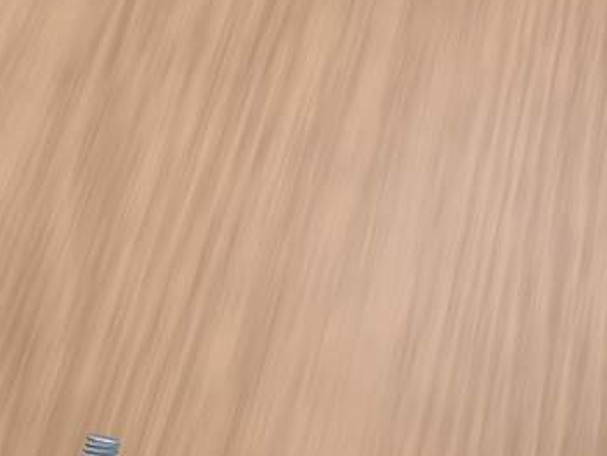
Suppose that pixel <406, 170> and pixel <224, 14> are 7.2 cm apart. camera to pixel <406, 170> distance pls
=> approximately 21.3 cm
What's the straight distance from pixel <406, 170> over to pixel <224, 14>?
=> 7.2 cm
